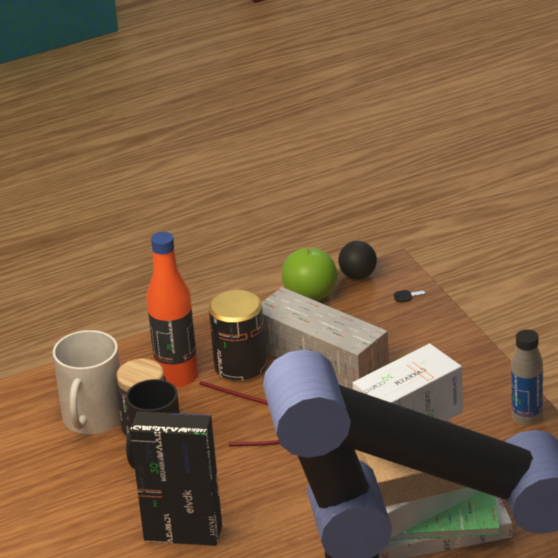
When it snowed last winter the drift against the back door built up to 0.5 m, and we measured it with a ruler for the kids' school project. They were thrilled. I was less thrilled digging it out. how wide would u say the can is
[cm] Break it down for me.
Depth ≈ 342.2 cm
Edges: (211, 338), (264, 333)
Span in pixels = √((264 − 211)² + (338 − 333)²) = 53 px
Focal length ≈ 2480 px
Actual span = depth × span in pixels ÷ focal length = 342.2 × 53 ÷ 2480 = 7.3 cm
